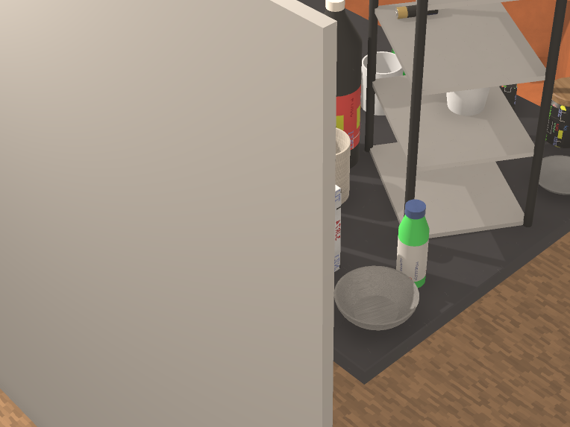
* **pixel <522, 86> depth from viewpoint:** 10.1 ft
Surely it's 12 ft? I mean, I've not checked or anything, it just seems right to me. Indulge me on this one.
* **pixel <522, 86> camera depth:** 10.1 ft
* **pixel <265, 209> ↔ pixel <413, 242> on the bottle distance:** 1.1 ft
